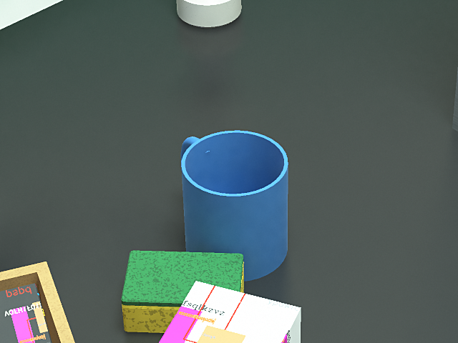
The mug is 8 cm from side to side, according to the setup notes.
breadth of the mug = 8 cm
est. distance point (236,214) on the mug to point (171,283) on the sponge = 7 cm
